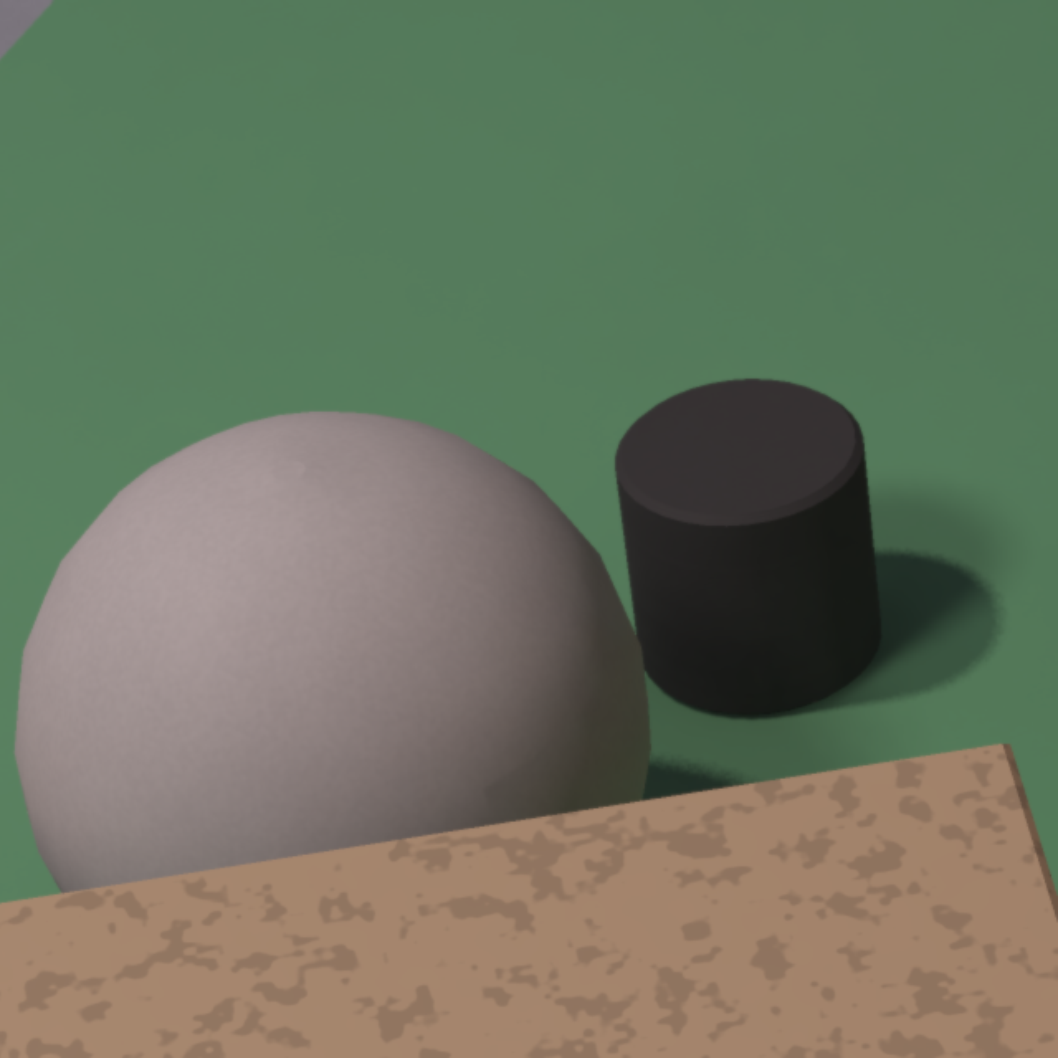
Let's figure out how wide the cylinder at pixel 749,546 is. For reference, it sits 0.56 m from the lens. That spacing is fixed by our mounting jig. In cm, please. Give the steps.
Distance from the camera = 56.0 cm (your figure)
Edges: (627, 558), (872, 535)
Apparent size = sqrt((872 - 627)**2 + (558 - 535)**2) = 246 px
Focal length ~ 5410 px
Real size = distance from the camera * apparent size / focal length = 56.0 * 246 / 5410 = 2.5 cm
